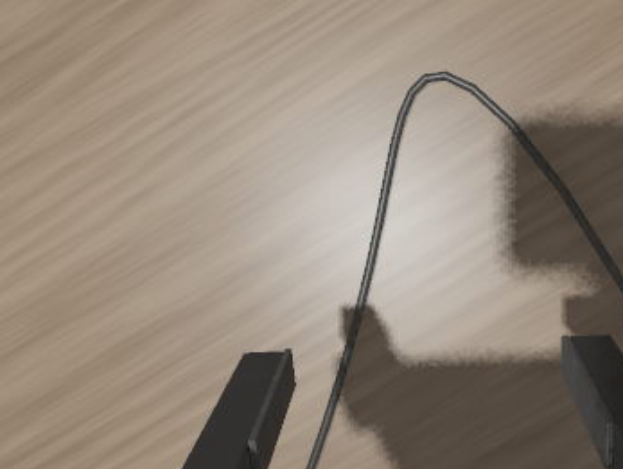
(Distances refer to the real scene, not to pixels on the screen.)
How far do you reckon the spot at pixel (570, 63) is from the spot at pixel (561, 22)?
Approximately 1.4 centimetres

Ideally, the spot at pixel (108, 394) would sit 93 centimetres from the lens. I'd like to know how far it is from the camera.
Approximately 21.9 centimetres

